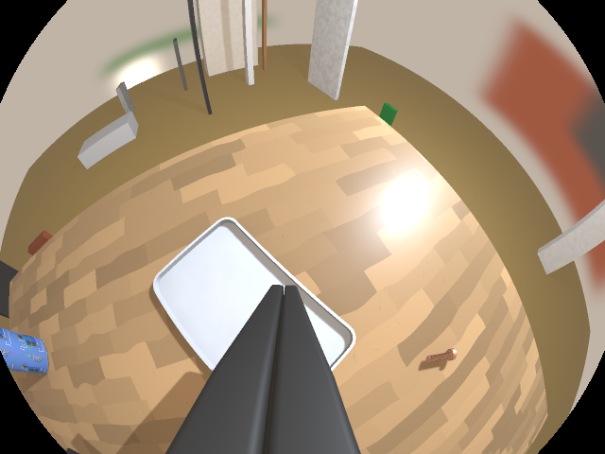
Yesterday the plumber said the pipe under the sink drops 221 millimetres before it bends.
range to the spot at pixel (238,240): 216 millimetres.
